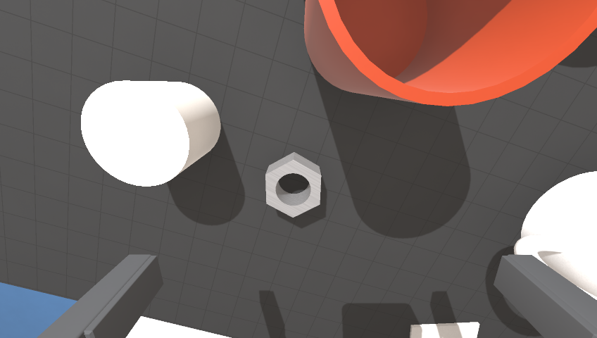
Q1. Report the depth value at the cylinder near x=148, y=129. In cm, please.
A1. I'd estimate 10.6 centimetres.

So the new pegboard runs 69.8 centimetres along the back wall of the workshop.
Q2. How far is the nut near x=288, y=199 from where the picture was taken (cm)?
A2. 15.5 centimetres.

